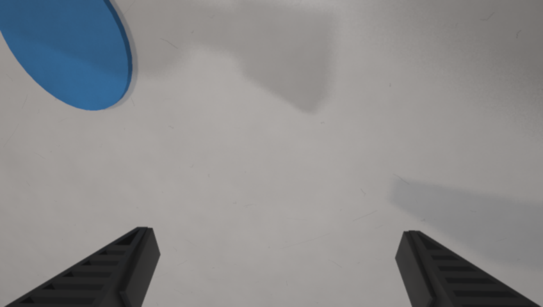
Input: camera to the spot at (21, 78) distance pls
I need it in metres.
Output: 0.227
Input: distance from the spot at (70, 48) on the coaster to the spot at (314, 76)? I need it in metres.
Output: 0.146
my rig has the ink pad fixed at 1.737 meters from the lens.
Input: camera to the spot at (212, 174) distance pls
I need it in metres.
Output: 0.22
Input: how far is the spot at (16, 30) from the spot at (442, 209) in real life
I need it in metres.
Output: 0.271
